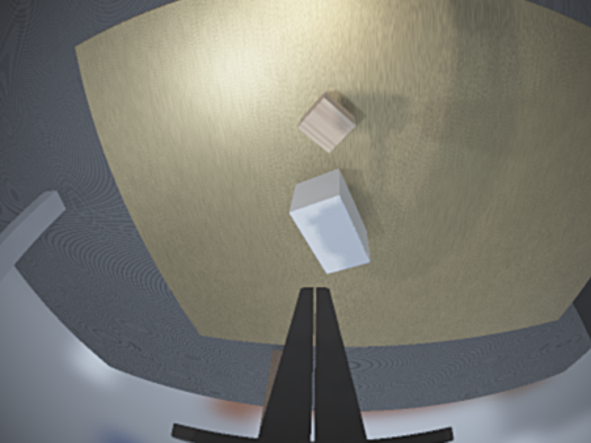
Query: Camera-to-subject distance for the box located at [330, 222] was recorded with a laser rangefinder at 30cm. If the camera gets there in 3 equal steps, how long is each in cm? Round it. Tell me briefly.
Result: That comes to 10cm.
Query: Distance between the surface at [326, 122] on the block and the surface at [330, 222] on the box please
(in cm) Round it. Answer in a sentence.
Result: The straight-line distance between the surface at [326, 122] on the block and the surface at [330, 222] on the box is 11cm.
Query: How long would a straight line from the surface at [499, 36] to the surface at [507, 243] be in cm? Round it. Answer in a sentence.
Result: Measured point to point, the surface at [499, 36] and the surface at [507, 243] are 32cm apart.
